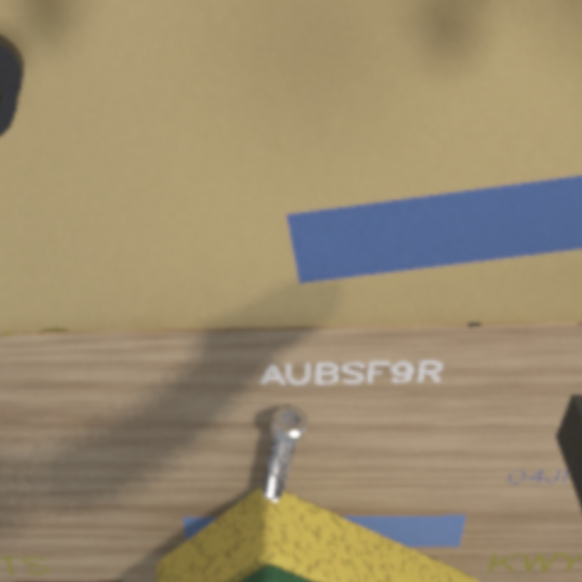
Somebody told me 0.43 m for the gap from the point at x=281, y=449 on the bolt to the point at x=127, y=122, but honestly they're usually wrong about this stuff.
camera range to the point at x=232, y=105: 0.179 m
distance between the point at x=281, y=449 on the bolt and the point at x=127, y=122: 0.103 m
